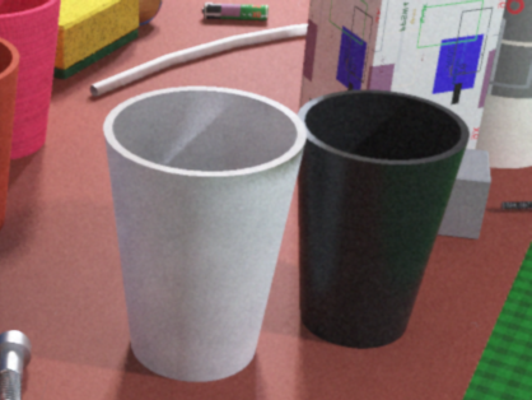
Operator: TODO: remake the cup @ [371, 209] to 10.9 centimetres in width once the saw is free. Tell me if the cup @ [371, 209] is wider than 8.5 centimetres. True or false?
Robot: false
